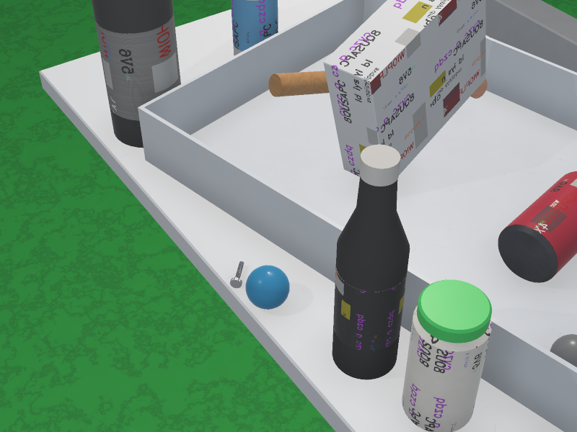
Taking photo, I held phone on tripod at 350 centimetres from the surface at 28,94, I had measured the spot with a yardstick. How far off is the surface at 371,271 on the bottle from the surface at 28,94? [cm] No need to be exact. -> 290 centimetres
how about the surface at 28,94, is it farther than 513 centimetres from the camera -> no
